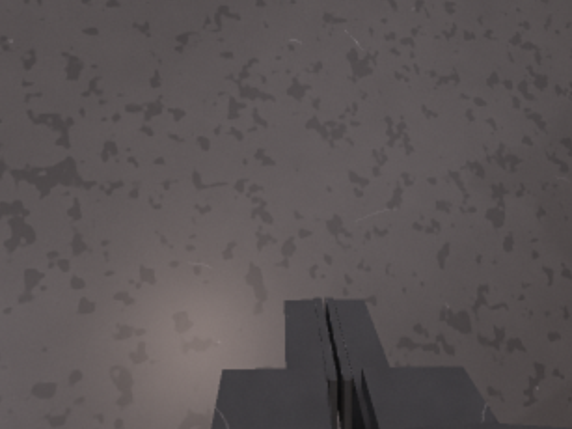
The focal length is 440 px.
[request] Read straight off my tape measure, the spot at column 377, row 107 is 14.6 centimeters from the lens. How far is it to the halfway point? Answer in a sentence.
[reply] It works out to 7.3 centimeters.
